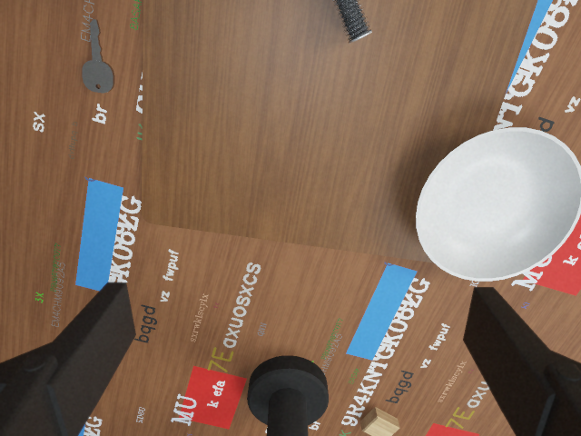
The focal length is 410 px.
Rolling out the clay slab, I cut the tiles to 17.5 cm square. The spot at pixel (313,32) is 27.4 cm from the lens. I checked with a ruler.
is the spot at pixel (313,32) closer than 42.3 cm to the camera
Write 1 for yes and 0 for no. 1
